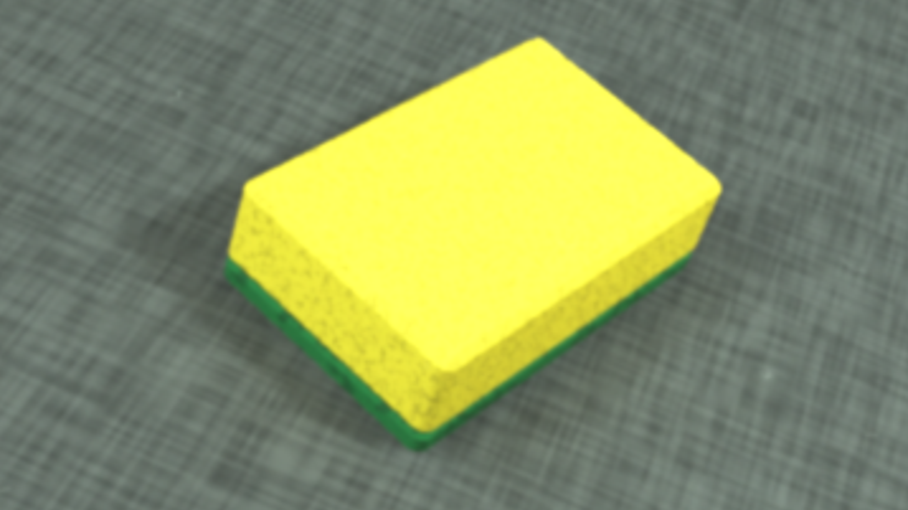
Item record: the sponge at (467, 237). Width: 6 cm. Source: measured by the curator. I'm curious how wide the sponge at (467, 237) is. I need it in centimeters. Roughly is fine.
6 cm
